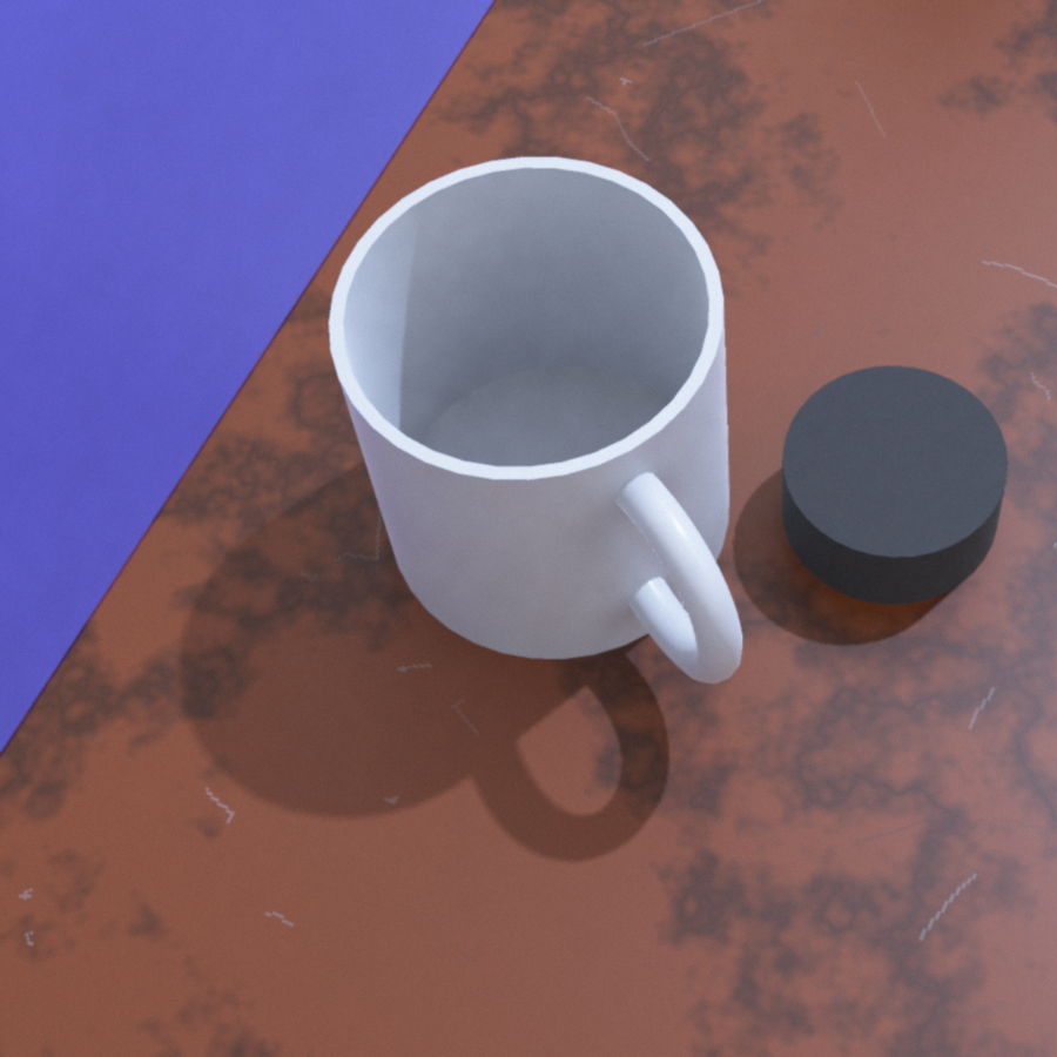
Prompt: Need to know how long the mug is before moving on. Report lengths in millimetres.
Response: Approximately 117 millimetres

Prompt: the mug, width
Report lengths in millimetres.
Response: Approximately 80 millimetres

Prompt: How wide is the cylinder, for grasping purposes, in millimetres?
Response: Approximately 52 millimetres

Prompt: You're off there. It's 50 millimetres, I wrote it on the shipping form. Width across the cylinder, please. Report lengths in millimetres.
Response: 50 millimetres

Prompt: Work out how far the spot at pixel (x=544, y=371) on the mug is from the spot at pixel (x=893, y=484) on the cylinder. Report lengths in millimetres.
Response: Approximately 95 millimetres

